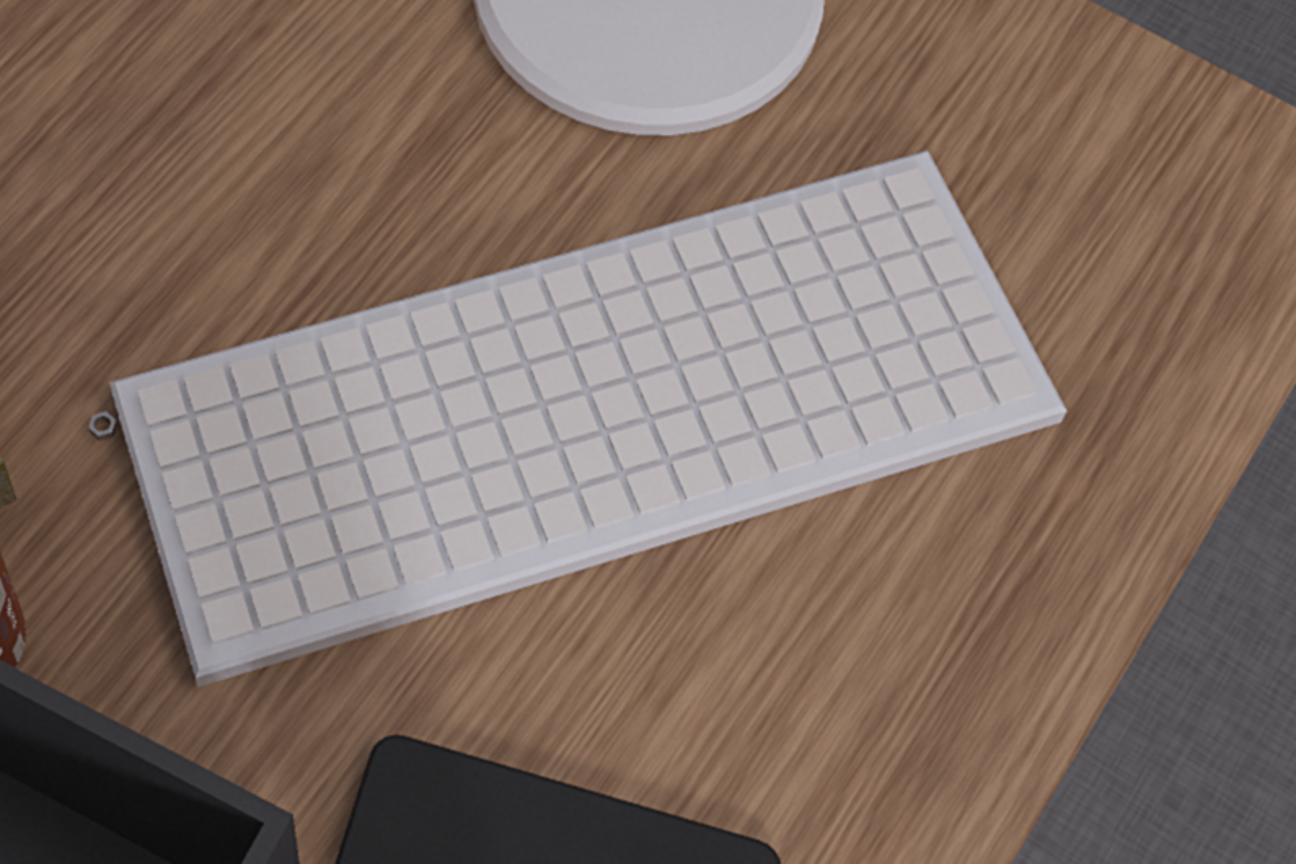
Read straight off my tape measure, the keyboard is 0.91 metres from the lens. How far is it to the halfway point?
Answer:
0.455 metres
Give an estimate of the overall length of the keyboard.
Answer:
0.355 metres
